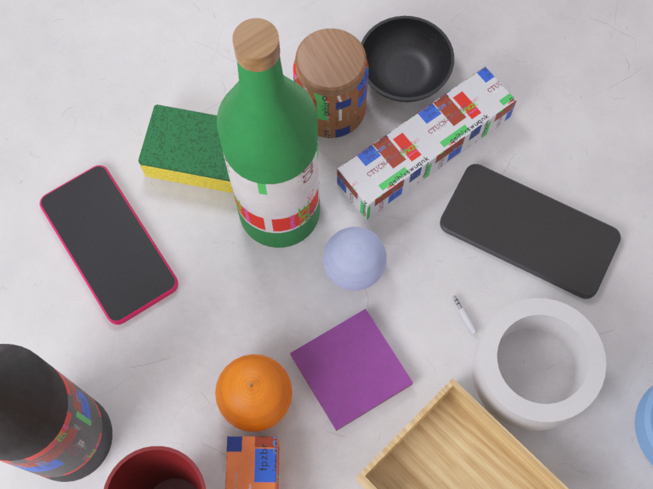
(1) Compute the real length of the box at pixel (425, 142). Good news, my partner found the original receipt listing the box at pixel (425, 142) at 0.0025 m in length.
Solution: About 0.18 m, going by the photo. Is 0.0025 m a typo?
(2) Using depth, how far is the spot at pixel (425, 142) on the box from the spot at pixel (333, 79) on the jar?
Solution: It's about 0.11 m.
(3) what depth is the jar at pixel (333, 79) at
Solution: It's 0.84 m away.
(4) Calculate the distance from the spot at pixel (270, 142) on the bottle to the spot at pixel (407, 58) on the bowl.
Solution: Somewhere around 0.3 m.
